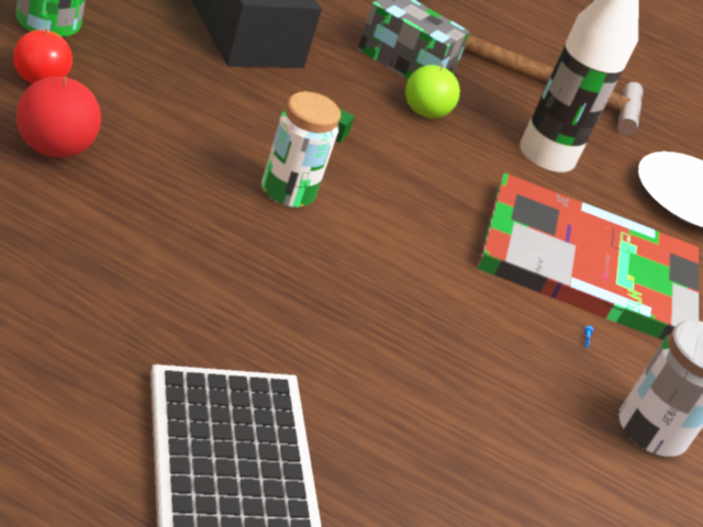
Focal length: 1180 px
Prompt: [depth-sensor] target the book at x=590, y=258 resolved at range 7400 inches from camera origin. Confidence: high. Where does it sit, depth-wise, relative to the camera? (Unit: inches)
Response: That 7400 inches doesn't fit this picture. I'd estimate 52 inches.

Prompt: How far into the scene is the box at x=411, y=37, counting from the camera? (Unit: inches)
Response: 59.9 inches.

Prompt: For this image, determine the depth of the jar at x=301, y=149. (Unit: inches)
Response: Around 48 inches.

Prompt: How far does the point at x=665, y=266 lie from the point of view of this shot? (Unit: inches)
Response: 53.2 inches.

